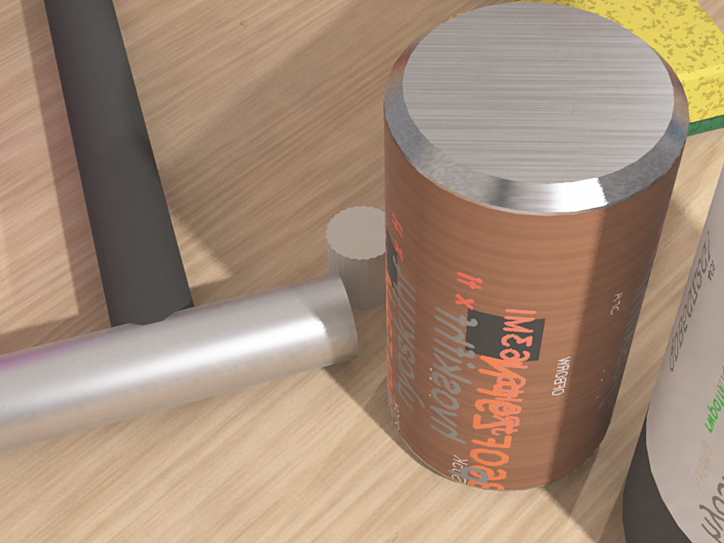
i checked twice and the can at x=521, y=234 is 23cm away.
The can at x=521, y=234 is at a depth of 23cm.
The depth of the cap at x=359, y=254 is 34.1cm.
